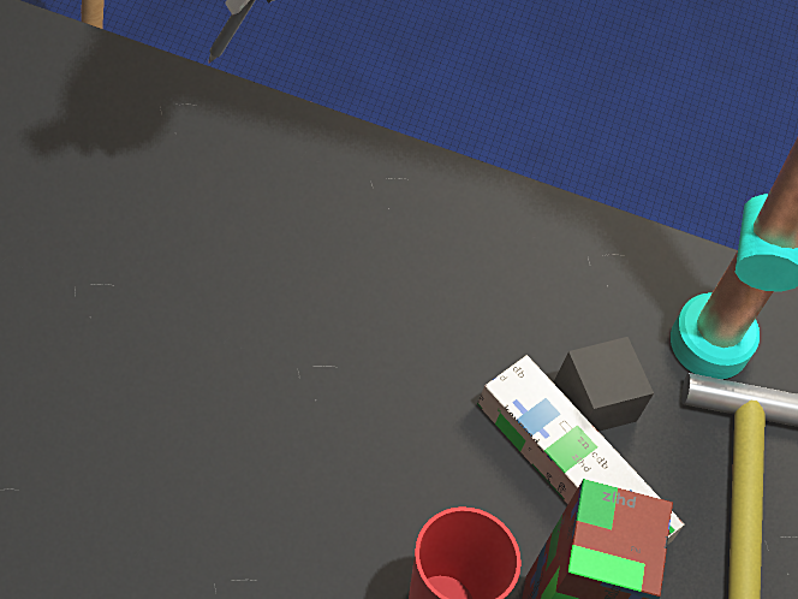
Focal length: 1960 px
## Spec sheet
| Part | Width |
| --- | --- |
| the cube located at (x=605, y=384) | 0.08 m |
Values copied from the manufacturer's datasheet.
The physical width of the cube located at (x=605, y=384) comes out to 0.08 m.
